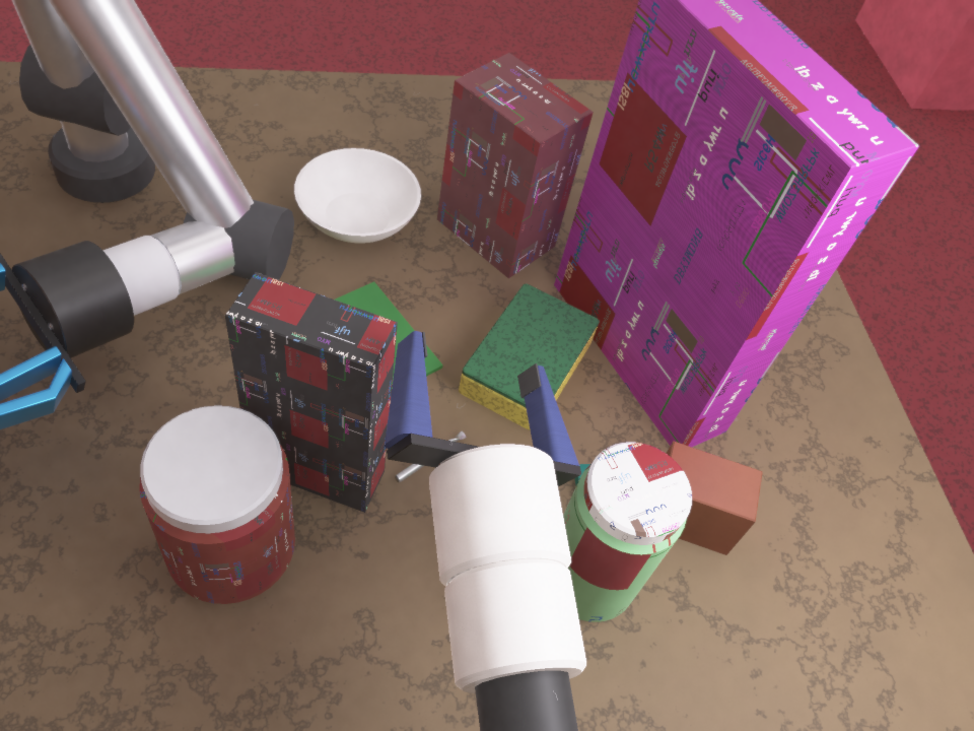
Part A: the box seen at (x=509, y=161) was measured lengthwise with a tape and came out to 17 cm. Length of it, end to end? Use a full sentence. The overall length of the box seen at (x=509, y=161) works out to 17 cm.
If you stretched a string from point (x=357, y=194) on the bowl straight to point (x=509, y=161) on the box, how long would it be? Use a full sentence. Measured point to point, point (x=357, y=194) on the bowl and point (x=509, y=161) on the box are 18.5 cm apart.
